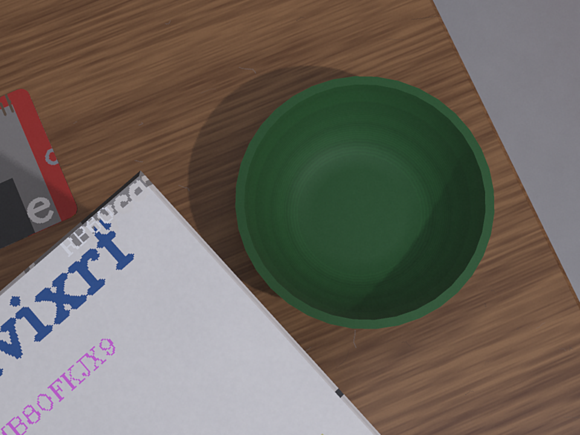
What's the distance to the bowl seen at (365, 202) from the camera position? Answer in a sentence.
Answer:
Its depth is about 318mm.
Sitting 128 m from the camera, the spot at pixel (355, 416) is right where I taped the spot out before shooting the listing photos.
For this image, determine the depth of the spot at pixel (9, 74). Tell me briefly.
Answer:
Looks like 332mm.
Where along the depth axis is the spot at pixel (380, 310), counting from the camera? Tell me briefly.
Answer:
Maybe 295mm.
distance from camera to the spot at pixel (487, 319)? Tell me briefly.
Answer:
Estimated at 314mm.
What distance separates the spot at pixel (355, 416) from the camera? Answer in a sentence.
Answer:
That 128 m doesn't fit this picture. I'd estimate 128mm.
